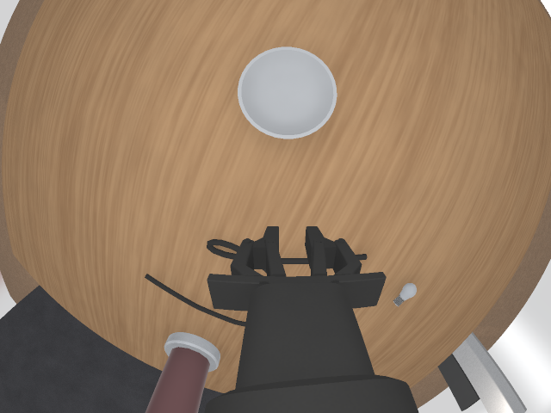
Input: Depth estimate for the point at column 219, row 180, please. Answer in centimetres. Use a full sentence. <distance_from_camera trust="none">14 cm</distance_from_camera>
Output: The point at column 219, row 180 sits 19.5 cm from the camera.
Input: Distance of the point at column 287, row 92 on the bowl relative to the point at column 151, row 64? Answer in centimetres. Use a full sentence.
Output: The segment joining the point at column 287, row 92 on the bowl and the point at column 151, row 64 has a length of 14.5 cm.
